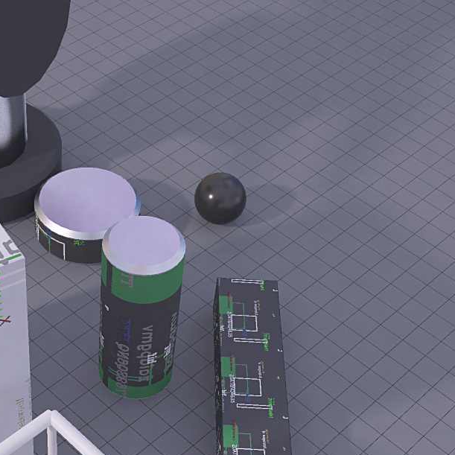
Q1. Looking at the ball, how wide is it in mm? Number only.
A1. 41

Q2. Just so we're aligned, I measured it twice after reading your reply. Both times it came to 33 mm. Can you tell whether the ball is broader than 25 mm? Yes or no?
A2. Yes

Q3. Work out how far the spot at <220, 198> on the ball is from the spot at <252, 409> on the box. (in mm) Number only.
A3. 165

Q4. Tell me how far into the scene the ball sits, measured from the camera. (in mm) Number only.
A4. 672

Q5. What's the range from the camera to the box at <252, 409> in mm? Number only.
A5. 557

